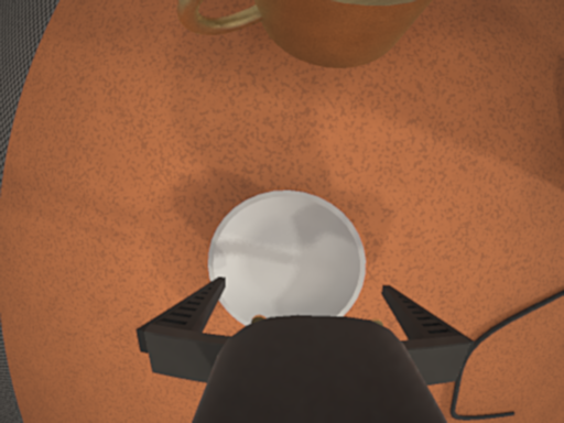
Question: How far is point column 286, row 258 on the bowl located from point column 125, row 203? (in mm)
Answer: 112 mm

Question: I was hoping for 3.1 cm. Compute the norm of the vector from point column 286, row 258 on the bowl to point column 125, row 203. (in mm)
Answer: 112 mm

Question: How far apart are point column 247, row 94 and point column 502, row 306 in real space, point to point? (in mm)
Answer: 236 mm

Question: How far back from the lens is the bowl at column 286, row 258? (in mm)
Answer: 171 mm

